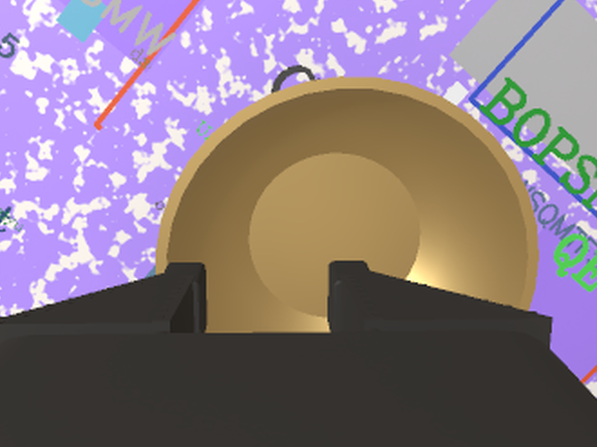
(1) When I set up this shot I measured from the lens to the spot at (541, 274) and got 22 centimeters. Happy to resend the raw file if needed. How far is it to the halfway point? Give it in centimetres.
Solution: 11
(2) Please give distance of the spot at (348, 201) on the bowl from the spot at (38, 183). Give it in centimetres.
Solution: 9.6
